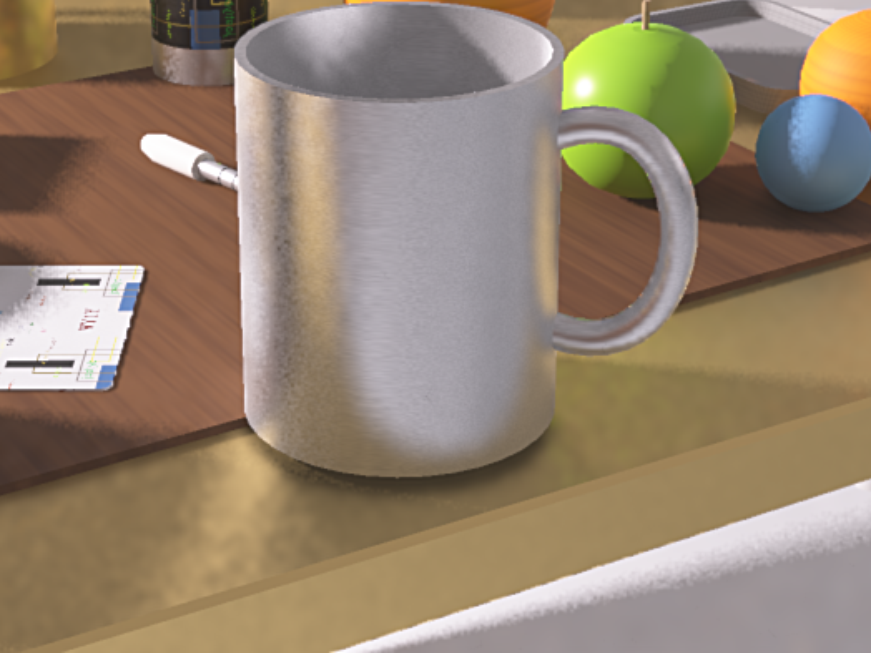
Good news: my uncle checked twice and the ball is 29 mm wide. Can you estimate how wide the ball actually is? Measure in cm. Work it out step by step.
Actual span: about 2.9 cm (from the question)
Answer: 2.9 cm
